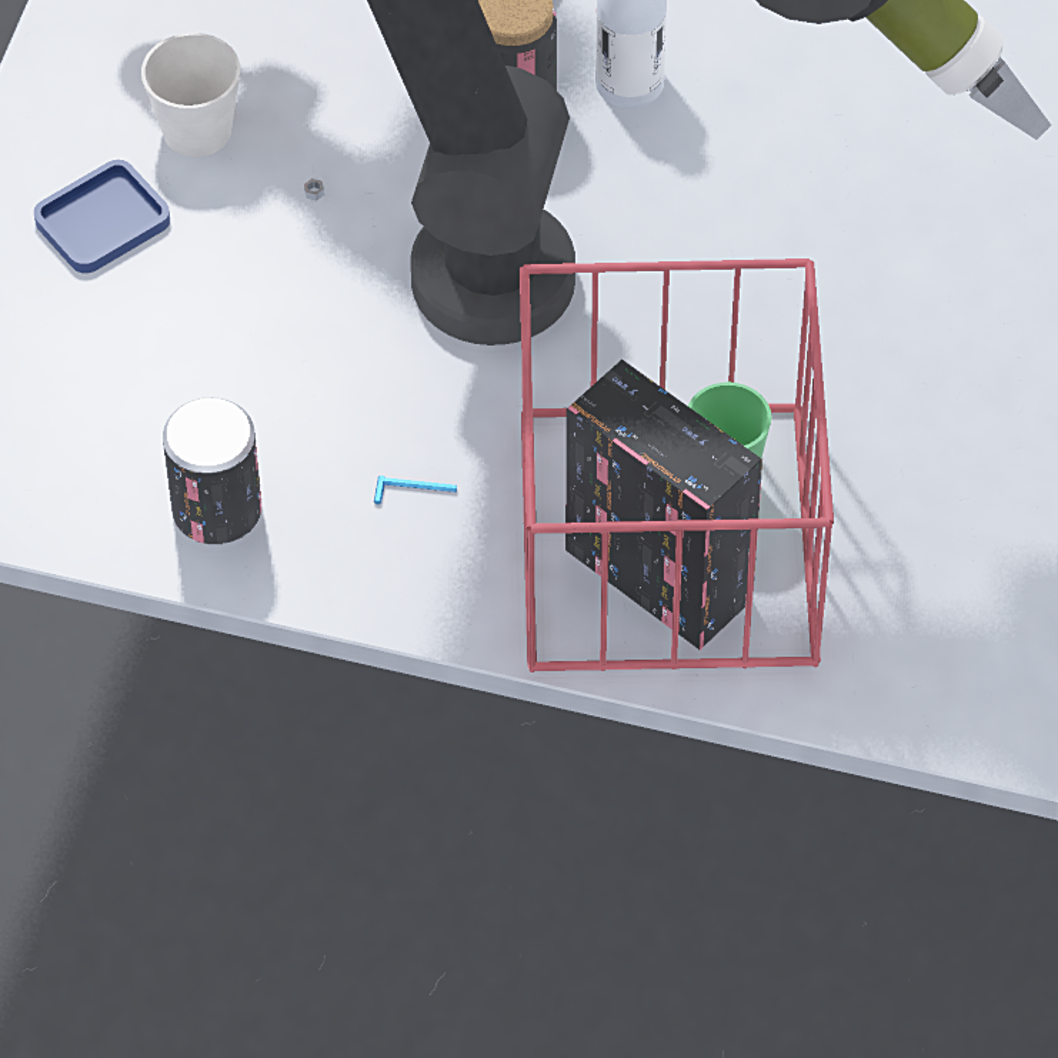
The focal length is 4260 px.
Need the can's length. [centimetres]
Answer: 13
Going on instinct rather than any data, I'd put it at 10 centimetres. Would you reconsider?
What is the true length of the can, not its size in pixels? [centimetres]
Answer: 13
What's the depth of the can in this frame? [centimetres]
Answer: 338
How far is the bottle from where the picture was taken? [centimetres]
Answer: 363
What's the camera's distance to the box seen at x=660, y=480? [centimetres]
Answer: 325
